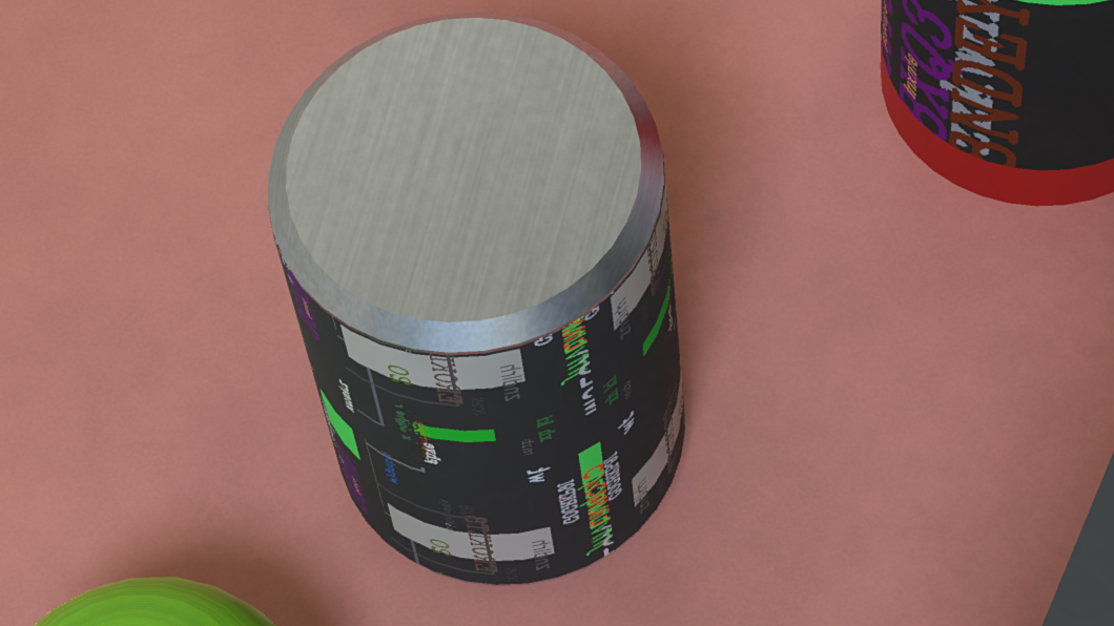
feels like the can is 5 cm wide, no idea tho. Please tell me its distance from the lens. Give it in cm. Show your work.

Actual size ≈ 7.2 cm
Edge pixels: (297, 314), (674, 284)
Apparent size = √((674 - 297)² + (314 - 284)²) = 378 px
Focal length ≈ 3300 px
Distance = focal length · actual size / apparent size = 3300 · 7.2 / 378 = 62.9 cm
